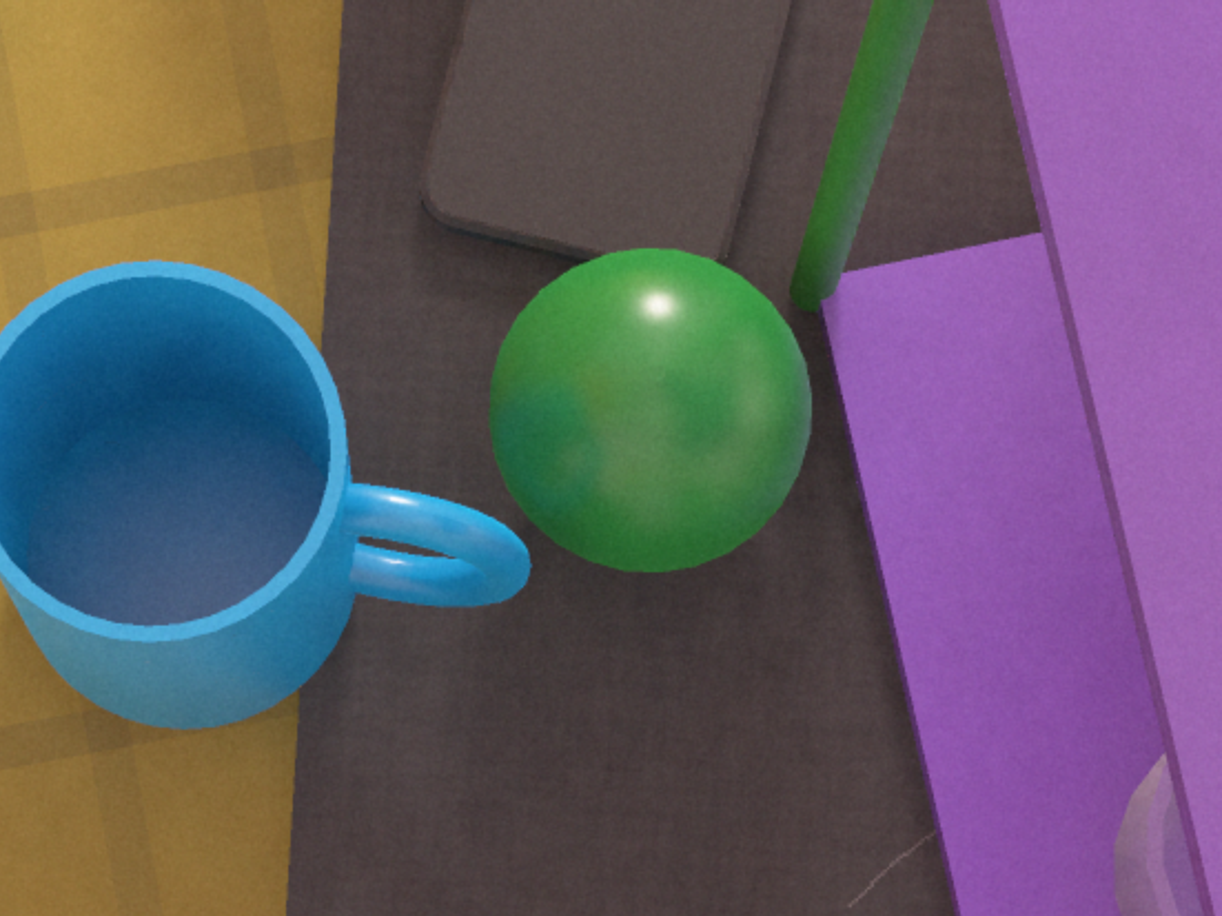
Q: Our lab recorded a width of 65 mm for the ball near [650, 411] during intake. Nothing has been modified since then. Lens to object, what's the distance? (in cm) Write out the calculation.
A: True span = 6.5 cm, as given
Opposite edges: (491, 410), (810, 410)
Span in the image = 810 - 491 = 319 px
Focal length ~ 4360 px
Depth = focal length * true span / span in the image = 4360 * 6.5 / 319 = 88.8 cm
